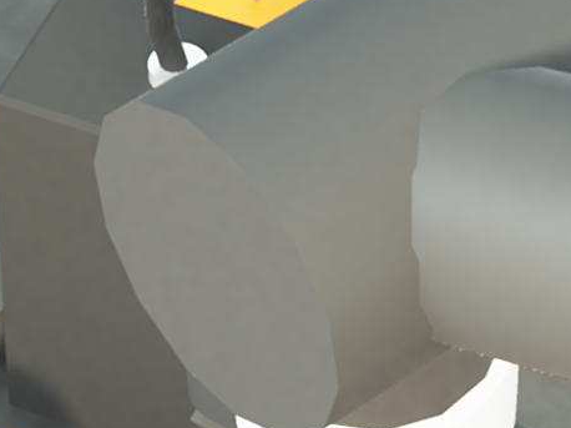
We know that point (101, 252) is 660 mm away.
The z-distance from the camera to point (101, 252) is 660 mm.
